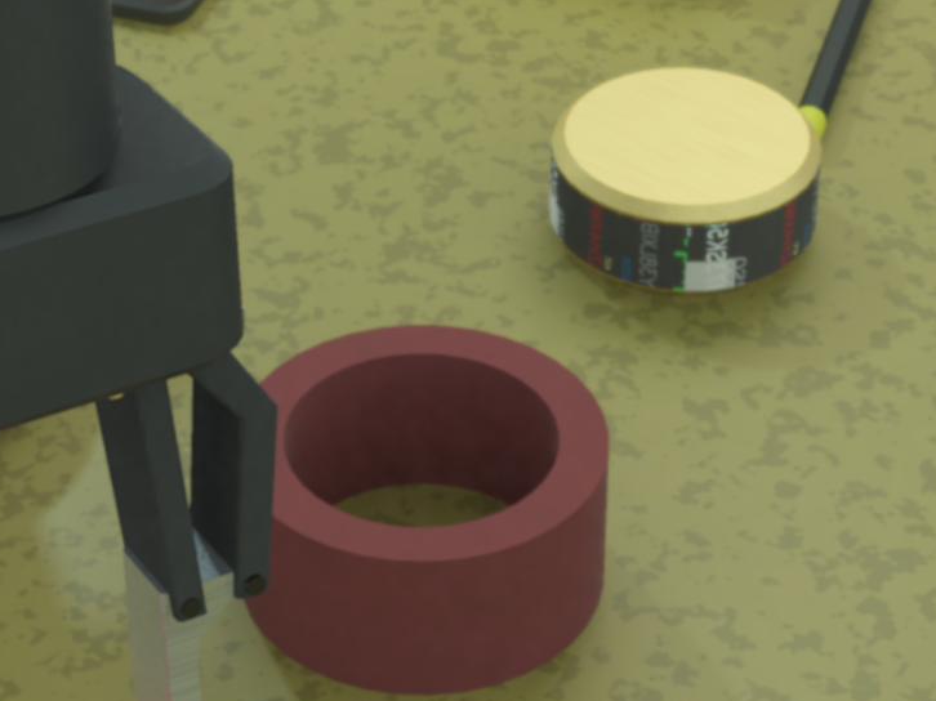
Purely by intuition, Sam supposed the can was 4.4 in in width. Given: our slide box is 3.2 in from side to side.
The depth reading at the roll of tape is 35.7 in.
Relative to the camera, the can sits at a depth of 42 in.
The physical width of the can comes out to 3.3 in.
